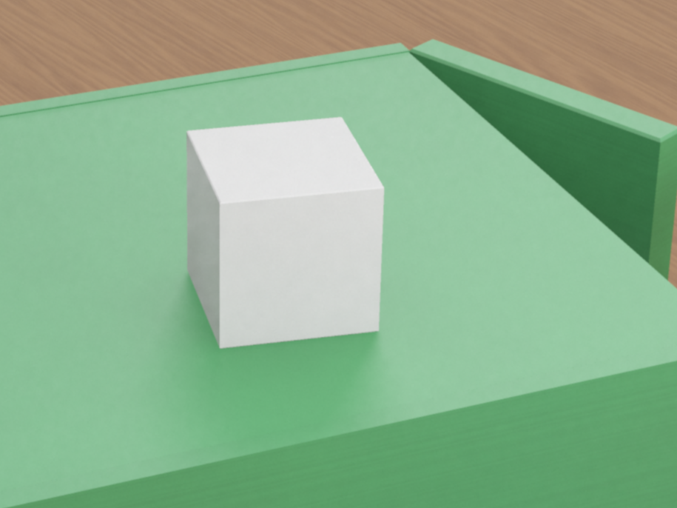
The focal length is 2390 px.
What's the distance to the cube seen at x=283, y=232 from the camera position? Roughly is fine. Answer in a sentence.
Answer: That's 67 centimeters.
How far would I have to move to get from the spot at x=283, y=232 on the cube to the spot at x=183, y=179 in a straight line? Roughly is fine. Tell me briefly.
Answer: Around 11 centimeters, point to point.
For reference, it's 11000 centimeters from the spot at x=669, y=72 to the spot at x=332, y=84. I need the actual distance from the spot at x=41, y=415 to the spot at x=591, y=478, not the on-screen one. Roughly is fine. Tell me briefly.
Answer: Roughly 16 centimeters.
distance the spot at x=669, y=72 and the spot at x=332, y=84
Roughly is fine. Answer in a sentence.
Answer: I think there's been a mix-up: it looks like 230 centimeters, not 11000 centimeters.
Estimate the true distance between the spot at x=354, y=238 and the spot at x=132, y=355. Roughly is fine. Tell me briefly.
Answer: ~7 centimeters
